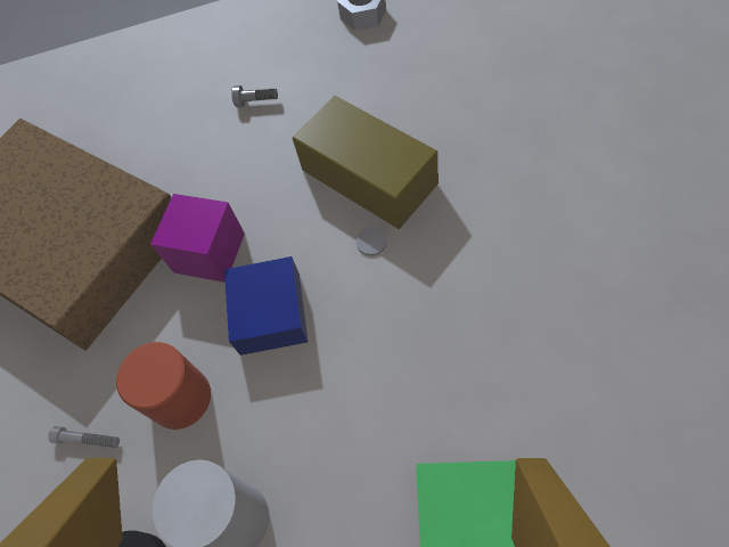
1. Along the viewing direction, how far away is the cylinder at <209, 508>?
10.6 inches
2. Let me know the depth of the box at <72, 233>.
14.8 inches
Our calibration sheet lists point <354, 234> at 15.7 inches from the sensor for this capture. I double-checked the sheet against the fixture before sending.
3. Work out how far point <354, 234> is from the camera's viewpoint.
15.7 inches
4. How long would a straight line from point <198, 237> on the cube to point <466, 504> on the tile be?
8.2 inches
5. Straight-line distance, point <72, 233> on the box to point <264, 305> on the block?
5.1 inches
